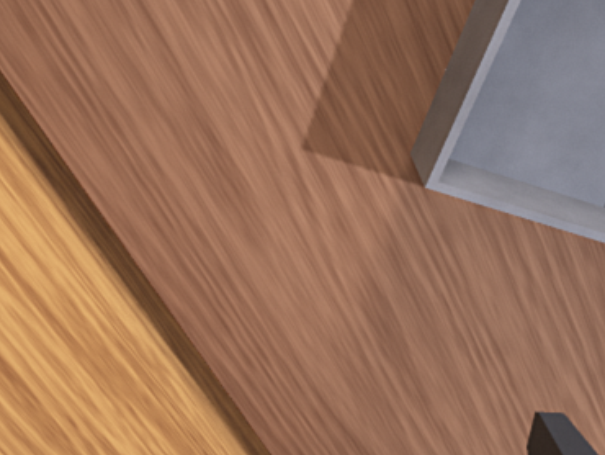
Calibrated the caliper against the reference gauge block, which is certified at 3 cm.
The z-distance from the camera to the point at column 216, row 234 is 42 cm.
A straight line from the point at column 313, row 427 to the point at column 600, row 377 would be 23 cm long.
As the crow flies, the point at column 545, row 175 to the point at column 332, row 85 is 15 cm.
